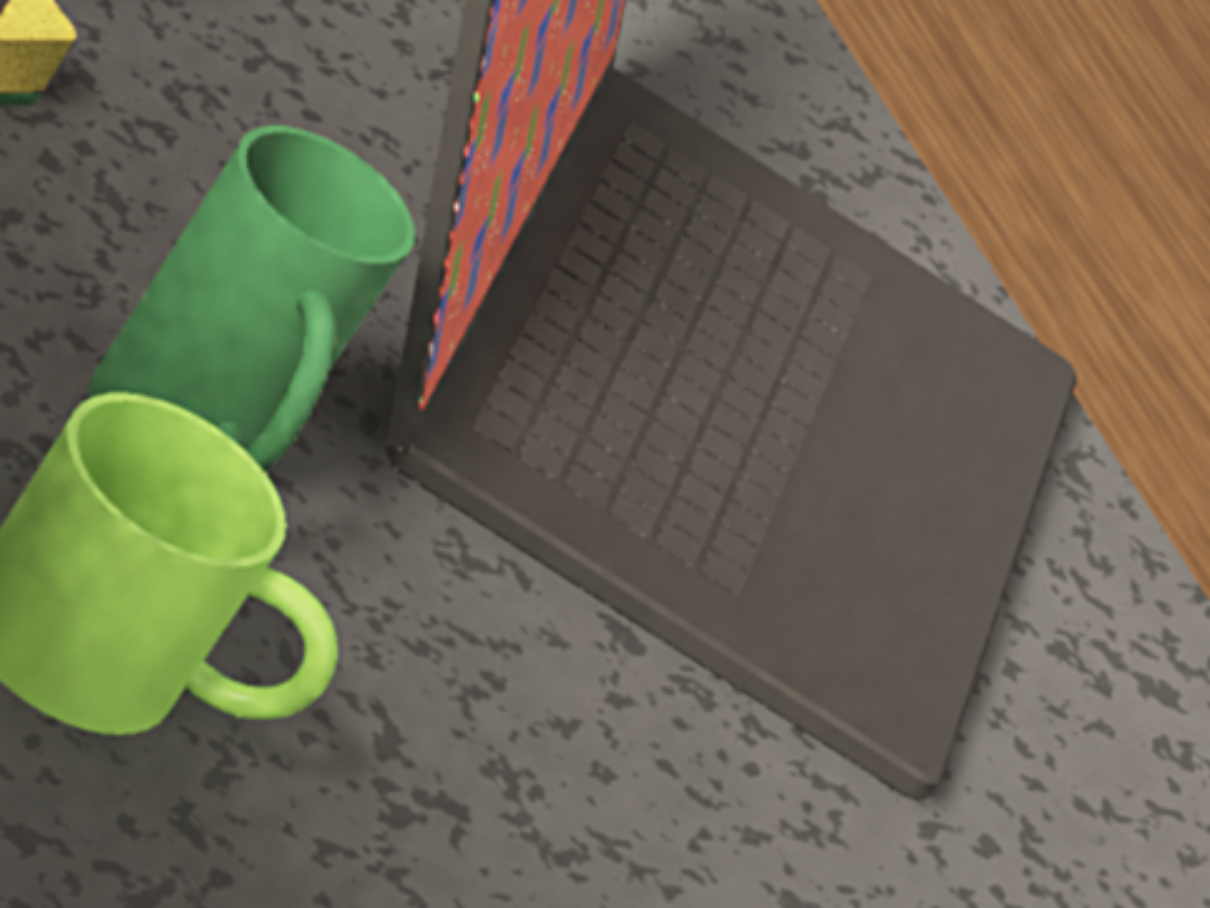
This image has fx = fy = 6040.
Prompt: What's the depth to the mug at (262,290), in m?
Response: around 1.97 m

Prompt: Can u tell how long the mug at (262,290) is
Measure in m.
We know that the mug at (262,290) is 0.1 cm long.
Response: 0.1 cm can't be right. It looks like about 0.1 m.

